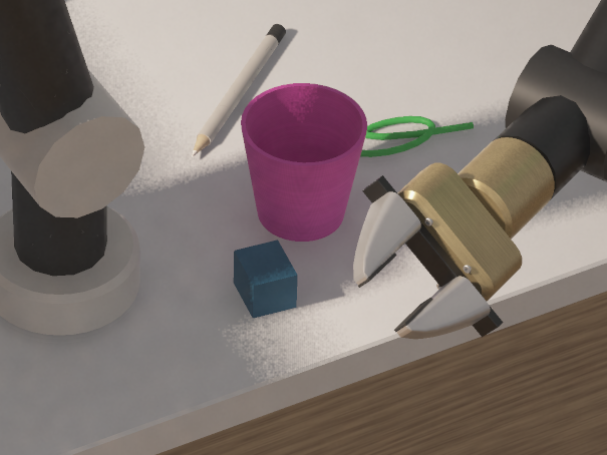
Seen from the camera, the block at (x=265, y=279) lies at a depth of 2.08 m.
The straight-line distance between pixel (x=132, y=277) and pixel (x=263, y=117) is 0.14 m.
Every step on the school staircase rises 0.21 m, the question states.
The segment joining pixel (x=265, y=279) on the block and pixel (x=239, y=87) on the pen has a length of 0.21 m.
